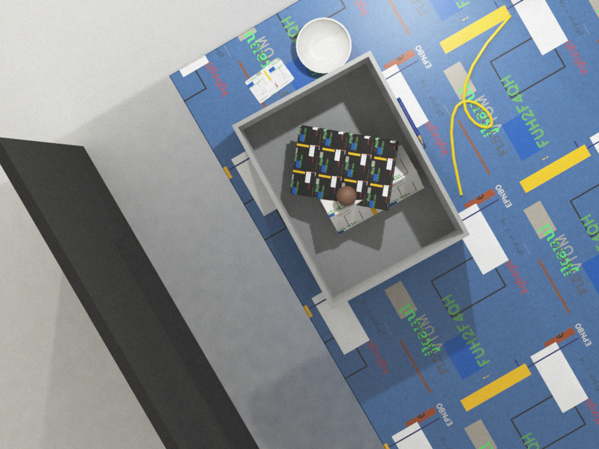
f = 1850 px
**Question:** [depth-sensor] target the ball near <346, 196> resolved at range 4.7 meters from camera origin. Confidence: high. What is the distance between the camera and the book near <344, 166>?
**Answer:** 4.7 meters

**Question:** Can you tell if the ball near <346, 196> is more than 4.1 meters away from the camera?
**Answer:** yes

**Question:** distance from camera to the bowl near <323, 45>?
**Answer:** 4.9 meters

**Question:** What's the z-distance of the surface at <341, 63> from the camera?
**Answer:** 4.8 meters

